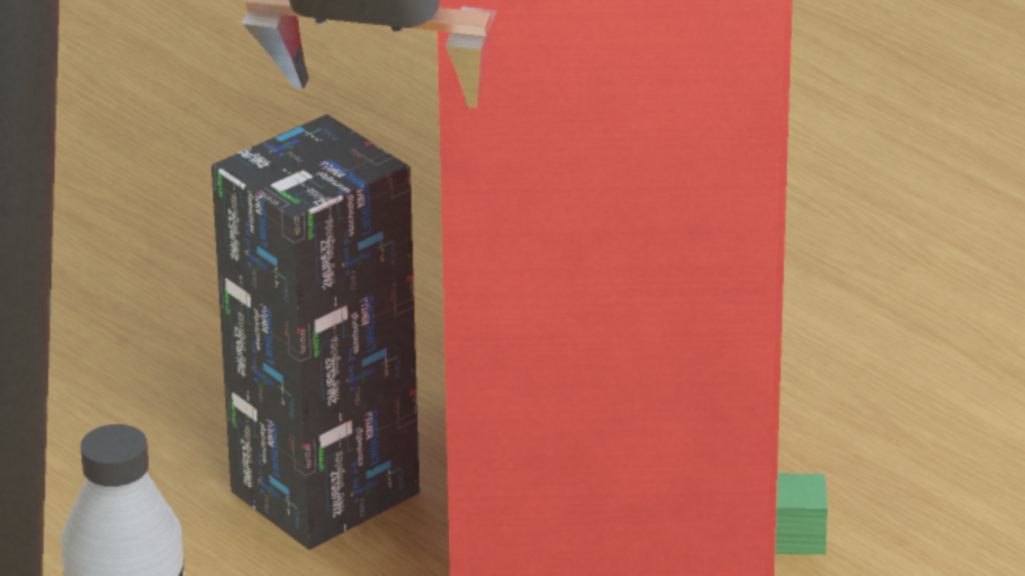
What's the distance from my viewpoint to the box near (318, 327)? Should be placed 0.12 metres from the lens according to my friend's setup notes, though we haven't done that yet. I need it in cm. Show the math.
Real size ≈ 9.5 cm
Edges: (222, 338), (413, 326)
Apparent size = √((413 − 222)² + (338 − 326)²) = 191 px
Focal length ≈ 3820 px
Depth = focal length × real size / apparent size = 3820 × 9.5 / 191 = 190.0 cm
